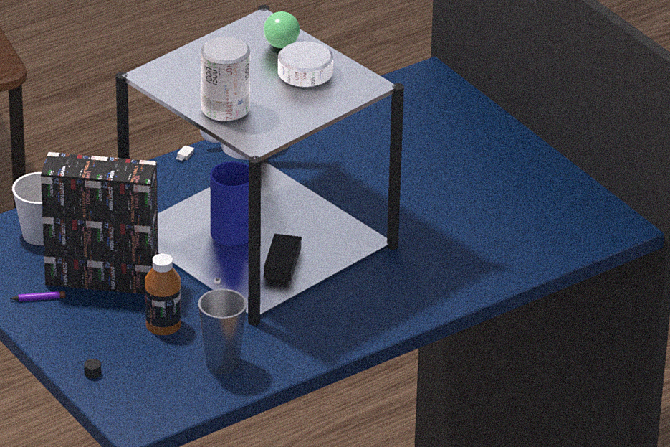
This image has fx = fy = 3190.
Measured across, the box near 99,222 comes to 0.18 m.
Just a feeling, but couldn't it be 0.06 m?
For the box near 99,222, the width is 0.18 m.
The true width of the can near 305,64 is 0.08 m.
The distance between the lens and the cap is 4.79 m.
